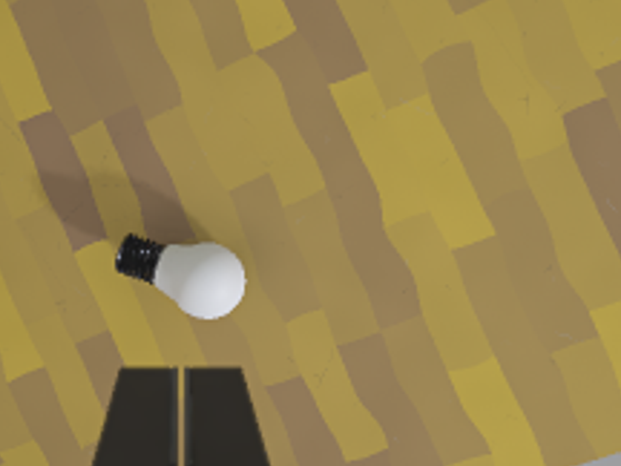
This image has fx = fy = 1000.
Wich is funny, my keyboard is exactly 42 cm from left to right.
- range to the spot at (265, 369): 32.7 cm.
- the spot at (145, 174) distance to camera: 32.5 cm.
